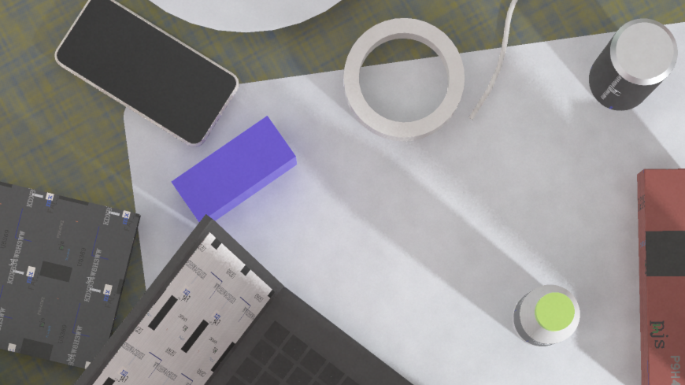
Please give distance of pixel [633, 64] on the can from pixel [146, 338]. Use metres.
About 0.43 m
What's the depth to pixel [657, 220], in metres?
About 1.59 m
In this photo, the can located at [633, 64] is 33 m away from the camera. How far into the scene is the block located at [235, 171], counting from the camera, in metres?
About 1.58 m
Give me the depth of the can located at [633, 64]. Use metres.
33 m can't be right. It looks like about 1.51 m.
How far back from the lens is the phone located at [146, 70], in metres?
About 1.63 m
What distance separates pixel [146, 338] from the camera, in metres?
About 1.45 m
